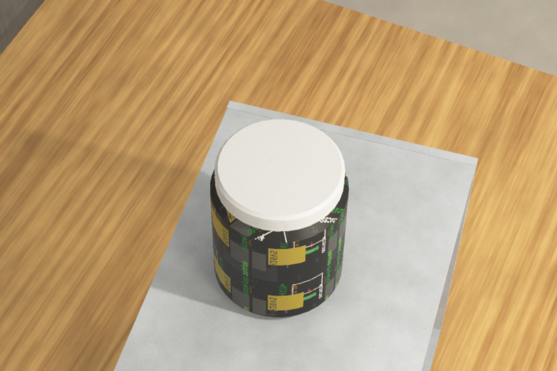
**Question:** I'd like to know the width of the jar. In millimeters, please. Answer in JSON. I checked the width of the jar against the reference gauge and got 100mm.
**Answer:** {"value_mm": 100}

